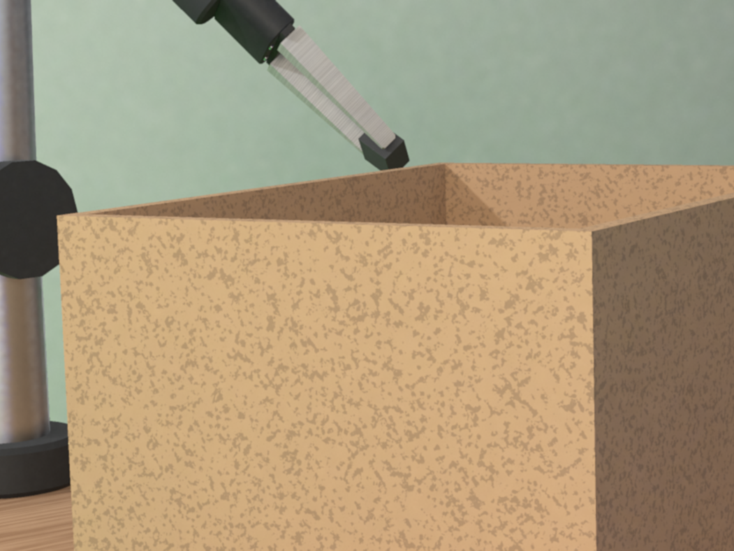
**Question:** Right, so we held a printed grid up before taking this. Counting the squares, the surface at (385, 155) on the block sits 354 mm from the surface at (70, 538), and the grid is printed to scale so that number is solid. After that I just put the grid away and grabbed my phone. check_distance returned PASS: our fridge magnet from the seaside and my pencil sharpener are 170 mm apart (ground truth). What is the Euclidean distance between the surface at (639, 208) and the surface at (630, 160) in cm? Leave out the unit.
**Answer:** 245.5

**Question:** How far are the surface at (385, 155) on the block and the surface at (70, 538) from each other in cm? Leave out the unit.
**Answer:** 35.4

